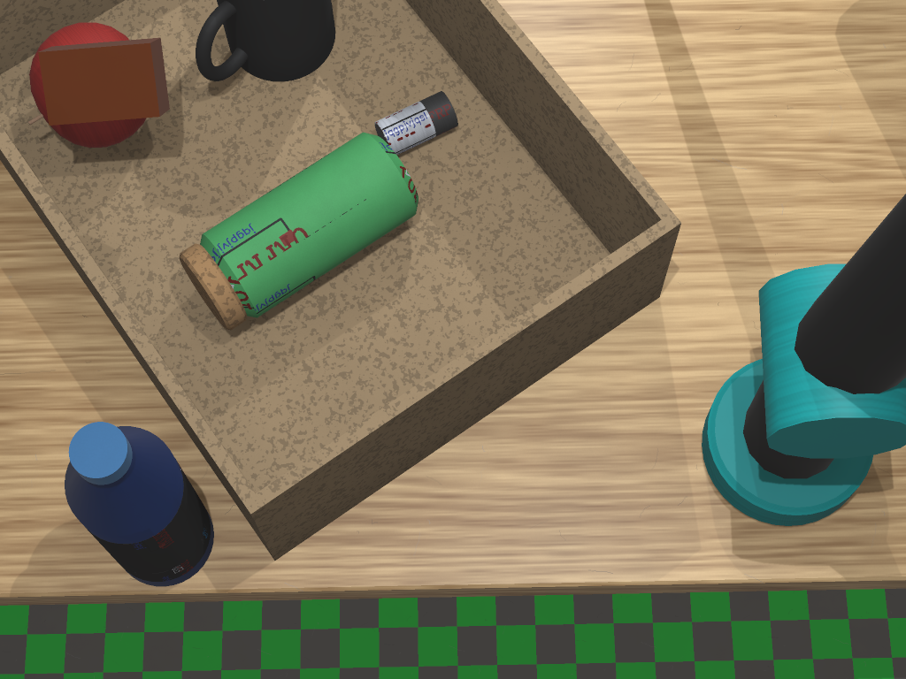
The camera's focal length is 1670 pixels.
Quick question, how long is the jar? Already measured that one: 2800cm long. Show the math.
2800cm can't be right, so I'll go by the picture.
Distance from the camera ≈ 104.5 cm
Edge pixels: (200, 295), (401, 164)
Span in the image = √((401 - 200)² + (295 - 164)²) = 240 px
Physical span = distance from the camera × span in the image / focal length = 104.5 × 240 / 1670 = 15.0 cm
